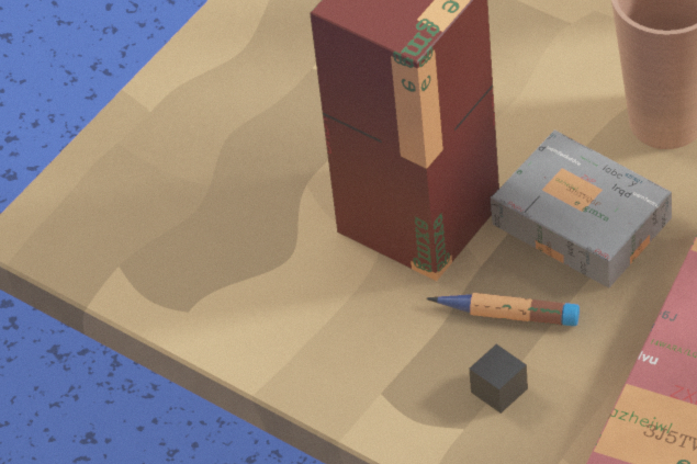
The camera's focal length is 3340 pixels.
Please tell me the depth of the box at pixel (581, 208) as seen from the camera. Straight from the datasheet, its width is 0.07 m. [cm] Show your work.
Actual size ~ 7.0 cm (as stated)
Edge pixels: (515, 171), (648, 244)
Apparent size = sqrt((648 - 515)**2 + (244 - 171)**2) = 152 px
Distance = focal length * actual size / apparent size = 3340 * 7.0 / 152 = 153.8 cm
